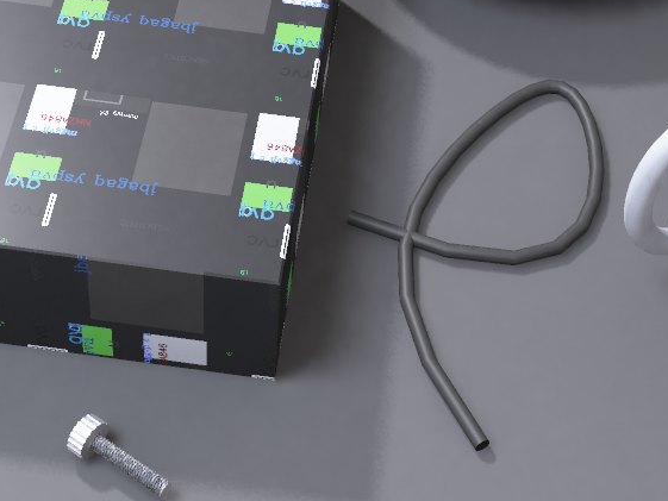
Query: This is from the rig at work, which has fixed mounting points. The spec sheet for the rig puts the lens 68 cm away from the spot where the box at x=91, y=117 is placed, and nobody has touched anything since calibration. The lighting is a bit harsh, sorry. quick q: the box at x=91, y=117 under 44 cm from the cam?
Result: no
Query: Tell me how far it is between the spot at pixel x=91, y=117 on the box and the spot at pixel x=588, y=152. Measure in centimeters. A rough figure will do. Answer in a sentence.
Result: The distance from the spot at pixel x=91, y=117 on the box to the spot at pixel x=588, y=152 is 23 cm.
